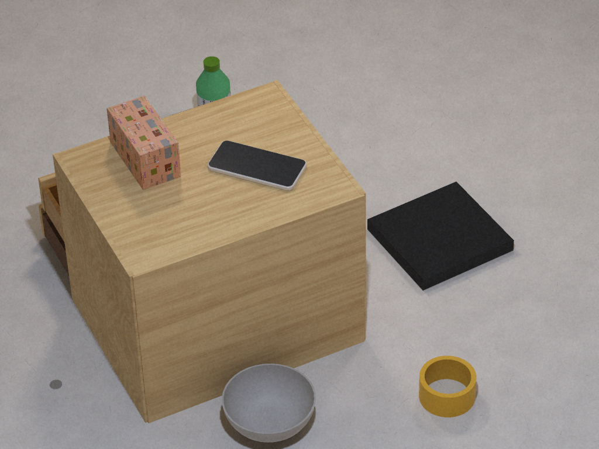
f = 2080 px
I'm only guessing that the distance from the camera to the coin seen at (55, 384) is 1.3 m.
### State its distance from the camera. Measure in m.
3.46 m

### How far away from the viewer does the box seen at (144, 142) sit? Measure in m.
3.29 m

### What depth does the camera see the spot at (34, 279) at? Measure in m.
3.65 m

